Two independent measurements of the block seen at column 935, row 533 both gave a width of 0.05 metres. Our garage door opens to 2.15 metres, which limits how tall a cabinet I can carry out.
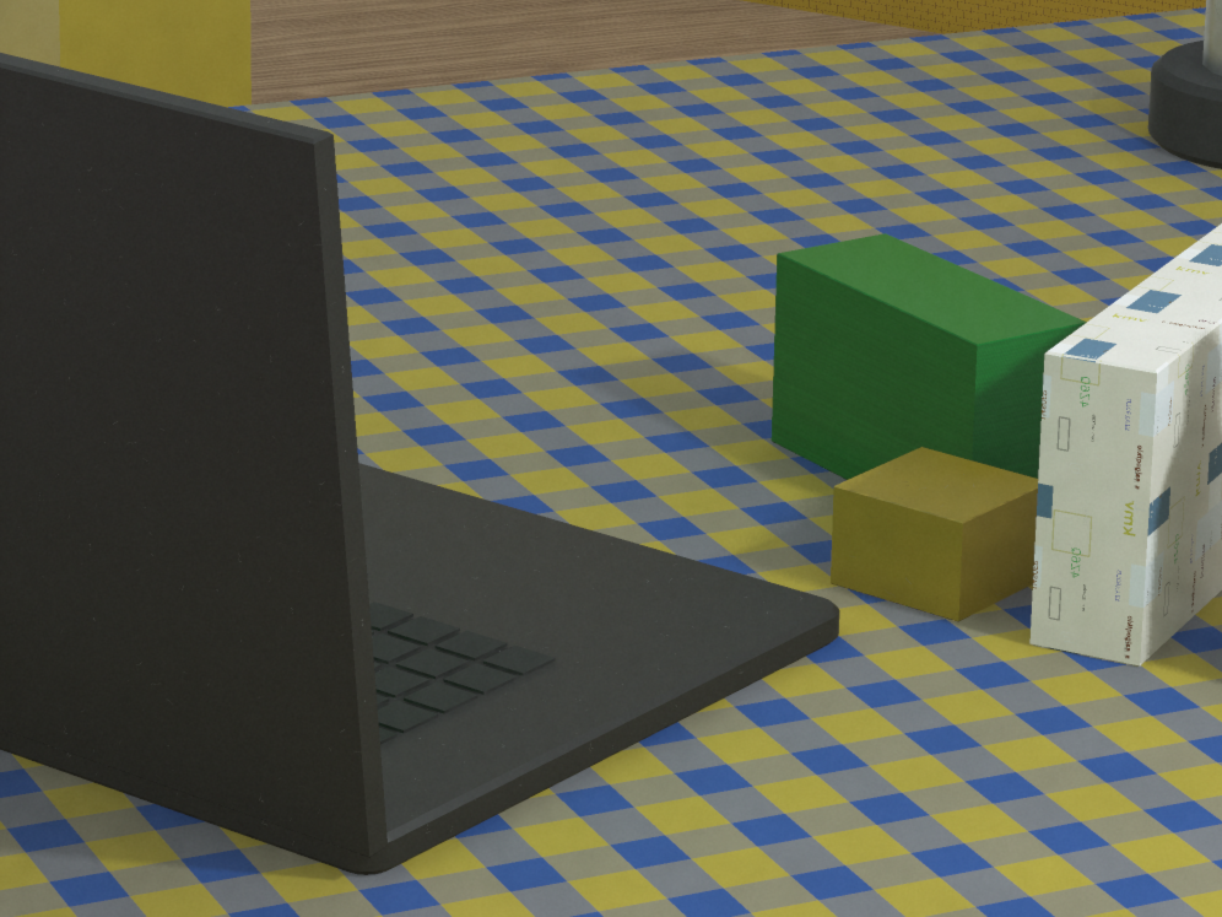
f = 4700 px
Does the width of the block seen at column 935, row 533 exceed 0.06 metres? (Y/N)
N
